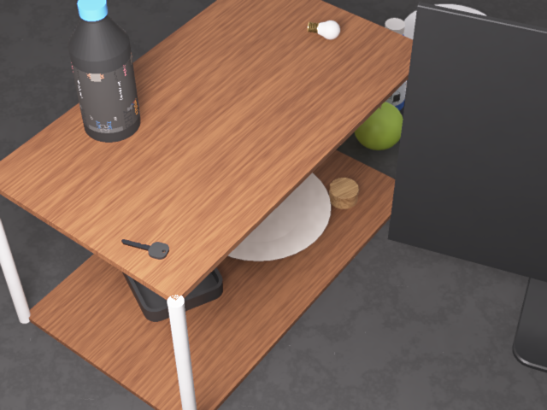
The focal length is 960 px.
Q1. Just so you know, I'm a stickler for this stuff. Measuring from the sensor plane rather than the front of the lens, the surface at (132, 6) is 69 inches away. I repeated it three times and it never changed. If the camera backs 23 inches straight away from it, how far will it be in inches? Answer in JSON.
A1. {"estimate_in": 92}

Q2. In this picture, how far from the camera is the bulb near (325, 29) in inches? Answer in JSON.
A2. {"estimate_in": 49}

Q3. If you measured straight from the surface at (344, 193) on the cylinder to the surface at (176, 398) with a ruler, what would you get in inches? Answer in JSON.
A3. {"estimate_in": 15}

